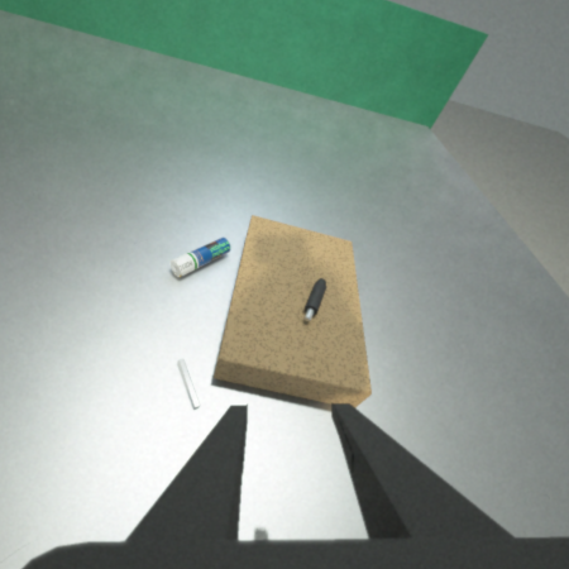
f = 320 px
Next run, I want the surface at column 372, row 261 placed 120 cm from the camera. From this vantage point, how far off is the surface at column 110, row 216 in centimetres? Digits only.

34

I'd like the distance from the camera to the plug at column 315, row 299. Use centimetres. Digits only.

29

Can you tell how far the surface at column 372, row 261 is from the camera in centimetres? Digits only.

42

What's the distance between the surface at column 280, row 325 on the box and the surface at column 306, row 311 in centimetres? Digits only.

3

